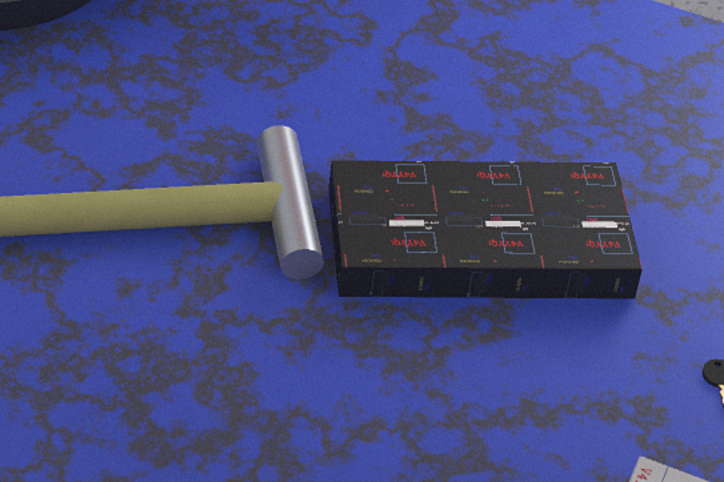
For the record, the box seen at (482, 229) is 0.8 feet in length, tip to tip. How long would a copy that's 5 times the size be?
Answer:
4 feet
